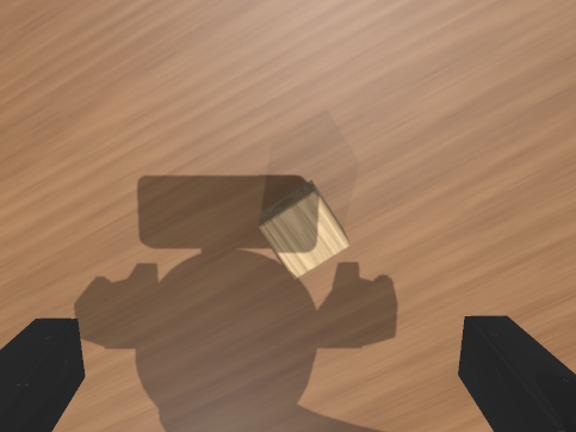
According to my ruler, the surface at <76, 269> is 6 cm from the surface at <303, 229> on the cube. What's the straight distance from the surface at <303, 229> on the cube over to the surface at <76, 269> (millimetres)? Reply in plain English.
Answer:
You said it's 60 mm.
